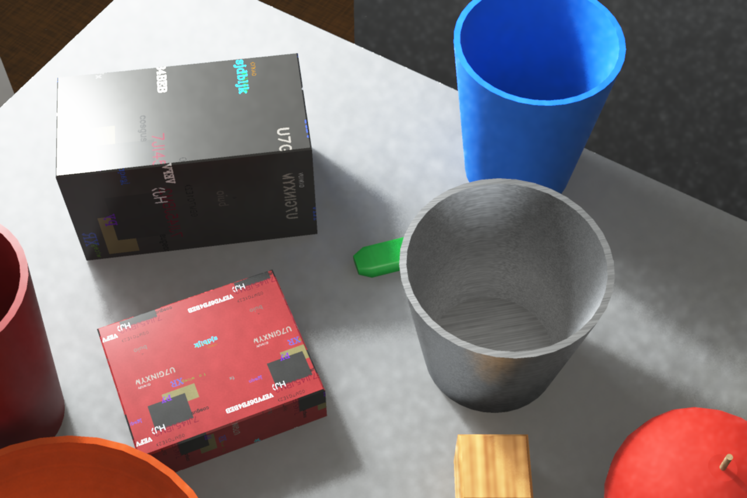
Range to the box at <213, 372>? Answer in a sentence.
The depth of the box at <213, 372> is 51.4cm.
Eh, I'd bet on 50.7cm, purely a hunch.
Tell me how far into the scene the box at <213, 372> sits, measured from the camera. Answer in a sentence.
The depth at the box at <213, 372> is 51.4cm.
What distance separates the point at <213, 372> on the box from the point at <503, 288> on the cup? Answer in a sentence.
The point at <213, 372> on the box and the point at <503, 288> on the cup are 14.8cm apart.
